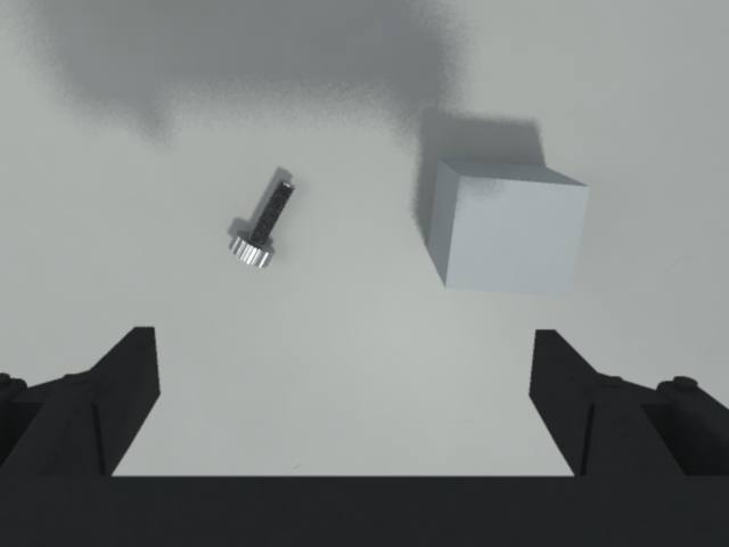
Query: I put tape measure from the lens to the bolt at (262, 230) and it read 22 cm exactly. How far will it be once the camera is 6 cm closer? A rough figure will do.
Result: 16 cm
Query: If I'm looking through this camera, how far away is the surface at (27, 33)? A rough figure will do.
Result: roughly 21 cm
